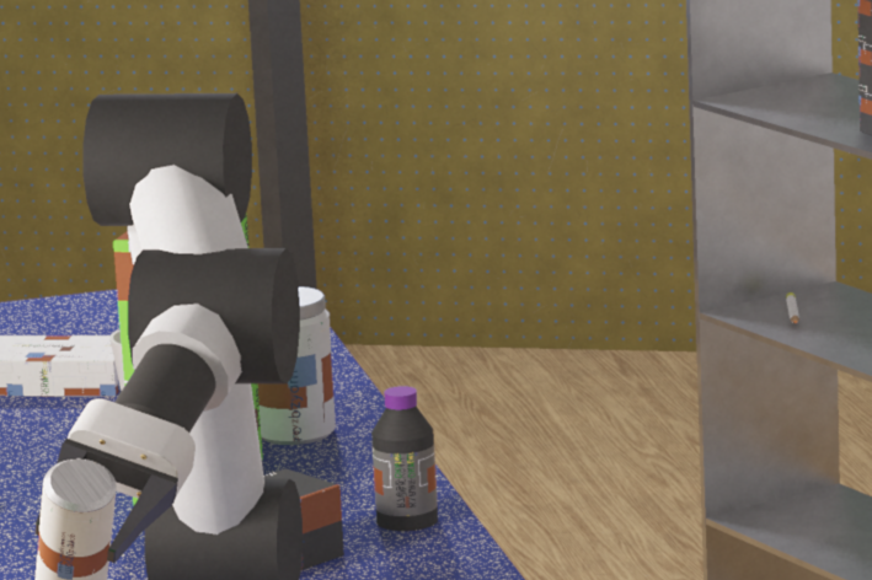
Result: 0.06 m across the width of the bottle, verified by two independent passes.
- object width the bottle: 0.06 m.
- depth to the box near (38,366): 4.41 m.
